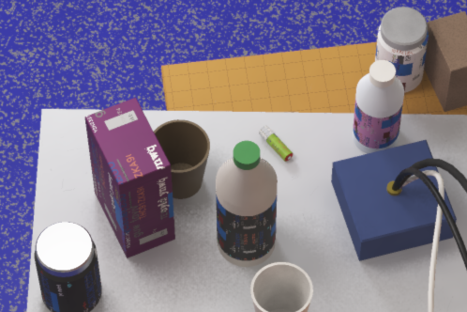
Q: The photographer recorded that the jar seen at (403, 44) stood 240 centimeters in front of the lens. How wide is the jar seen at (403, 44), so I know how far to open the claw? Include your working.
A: Distance from the camera = 240.0 cm (your figure)
Edge pixels: (377, 45), (425, 52)
Size in pixels = sqrt((425 - 377)^2 + (52 - 45)^2) = 49 px
Focal length: about 1960 px
True size = distance from the camera * size in pixels / focal length = 240.0 * 49 / 1960 = 6.0 cm
